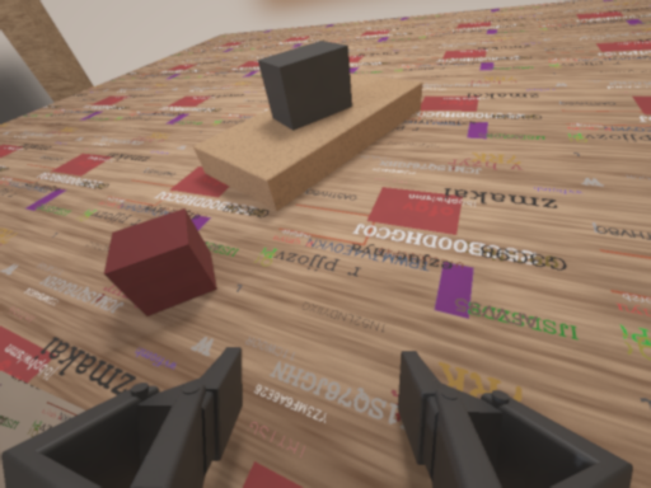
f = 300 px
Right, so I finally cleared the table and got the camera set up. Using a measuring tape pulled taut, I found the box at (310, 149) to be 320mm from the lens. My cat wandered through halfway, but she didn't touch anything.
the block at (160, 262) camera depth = 212mm.
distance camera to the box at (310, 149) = 320mm.
